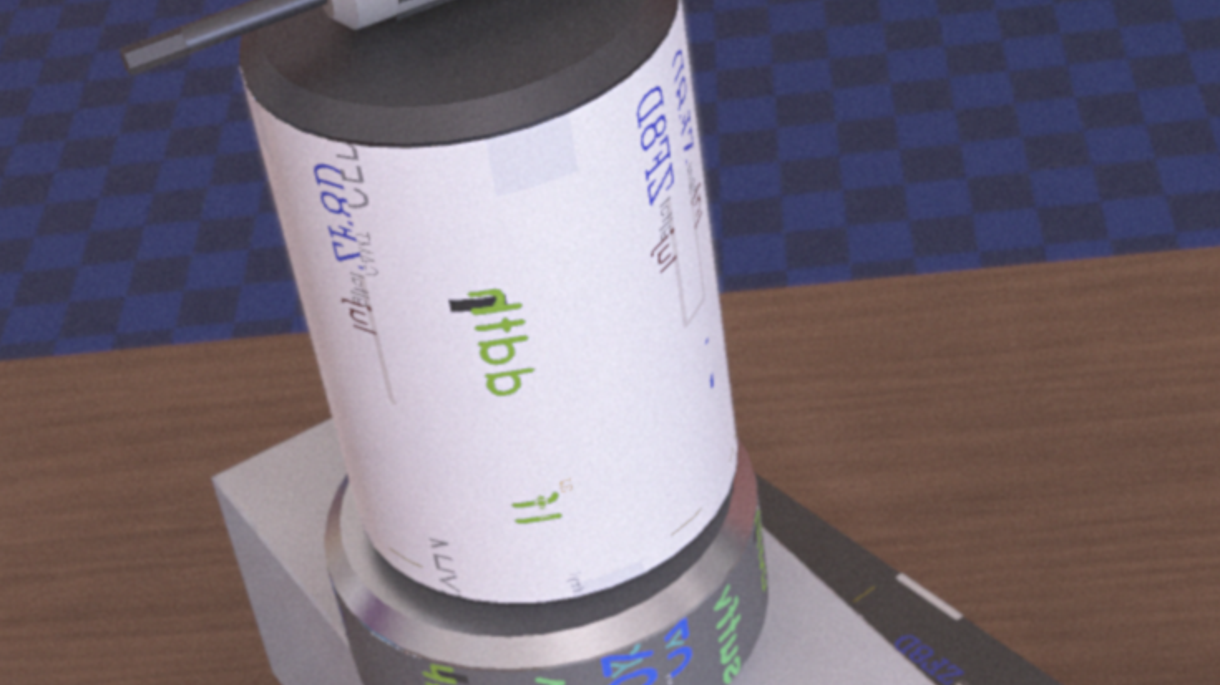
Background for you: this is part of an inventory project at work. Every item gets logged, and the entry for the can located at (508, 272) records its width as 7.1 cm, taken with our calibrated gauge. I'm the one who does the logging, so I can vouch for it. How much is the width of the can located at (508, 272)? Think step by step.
Real size ≈ 7.1 cm (as stated)
Answer: 7.1 cm
